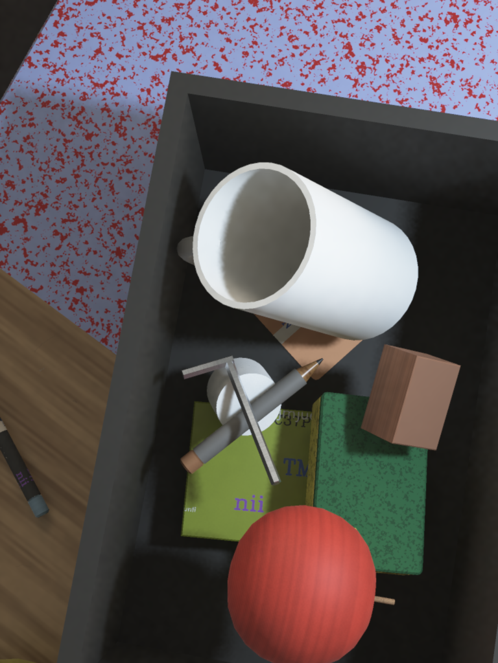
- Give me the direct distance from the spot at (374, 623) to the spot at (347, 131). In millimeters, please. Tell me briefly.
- About 271 millimetres, straight-line.
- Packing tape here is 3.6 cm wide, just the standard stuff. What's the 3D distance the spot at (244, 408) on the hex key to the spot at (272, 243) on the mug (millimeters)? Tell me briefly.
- Around 94 millimetres, point to point.
